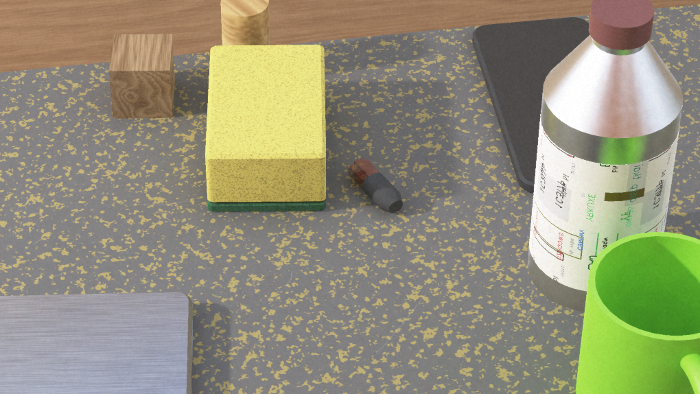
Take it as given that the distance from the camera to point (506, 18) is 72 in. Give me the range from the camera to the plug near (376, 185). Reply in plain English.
48 in.

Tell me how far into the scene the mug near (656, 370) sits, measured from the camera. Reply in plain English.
The depth is 41 in.

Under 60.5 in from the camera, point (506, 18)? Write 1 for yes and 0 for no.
0

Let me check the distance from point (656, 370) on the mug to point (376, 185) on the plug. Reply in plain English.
It comes to 9.5 in.

